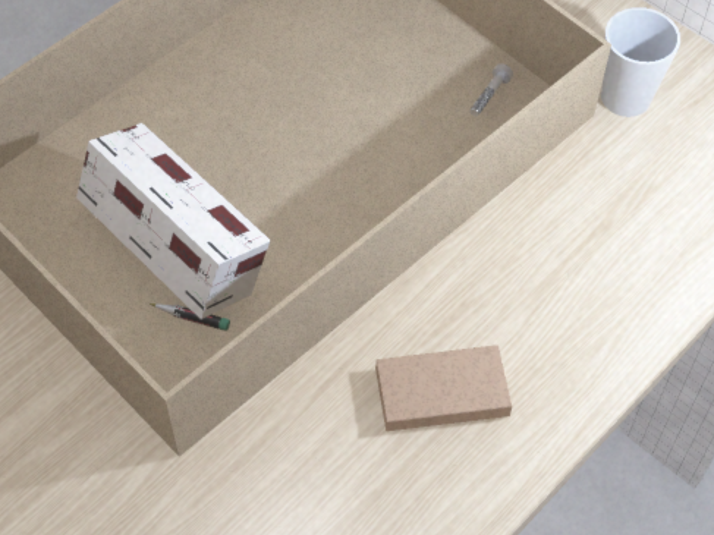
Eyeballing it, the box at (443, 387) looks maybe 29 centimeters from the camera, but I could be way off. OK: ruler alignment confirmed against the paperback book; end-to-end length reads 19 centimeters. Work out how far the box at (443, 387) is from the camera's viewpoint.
134 centimeters
